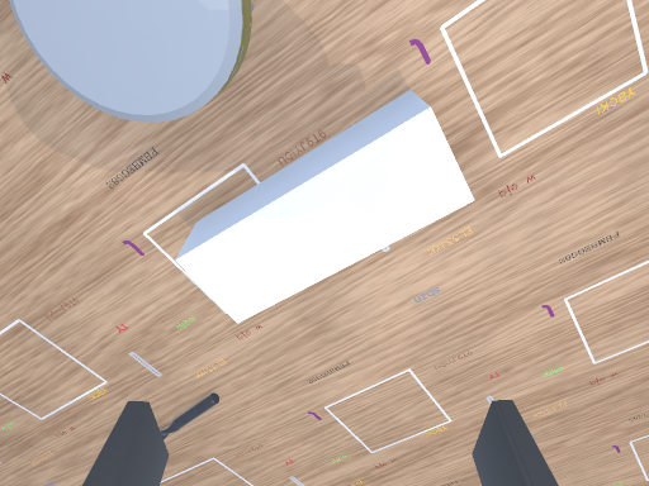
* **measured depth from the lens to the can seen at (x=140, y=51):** 153mm
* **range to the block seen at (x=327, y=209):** 183mm
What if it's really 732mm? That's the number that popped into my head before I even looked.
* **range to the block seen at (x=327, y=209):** 183mm
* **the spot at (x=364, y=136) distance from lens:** 179mm
